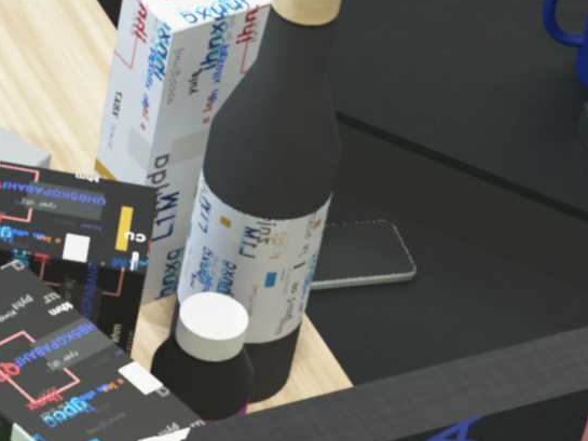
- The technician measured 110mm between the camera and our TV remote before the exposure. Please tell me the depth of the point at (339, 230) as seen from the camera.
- That's 2983mm.
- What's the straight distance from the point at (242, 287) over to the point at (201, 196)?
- I get 46mm.
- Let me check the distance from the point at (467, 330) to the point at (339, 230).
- ~147mm
